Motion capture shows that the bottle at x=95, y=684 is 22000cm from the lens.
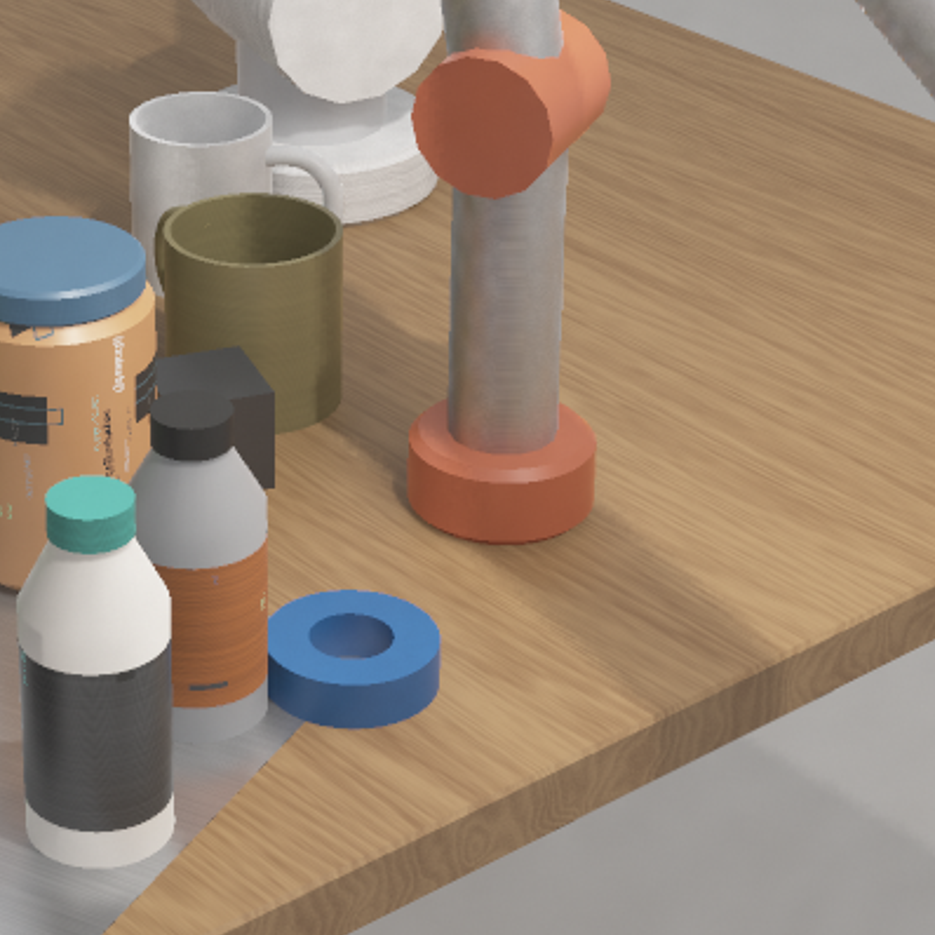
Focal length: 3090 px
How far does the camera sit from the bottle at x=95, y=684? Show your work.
22000cm can't be right, so I'll go by the picture.
Physical size ≈ 5.1 cm
Endpoints: (21, 673), (171, 670)
Apparent size = √((171 − 21)² + (673 − 670)²) = 150 px
Depth = focal length × physical size / apparent size = 3090 × 5.1 / 150 = 105.1 cm
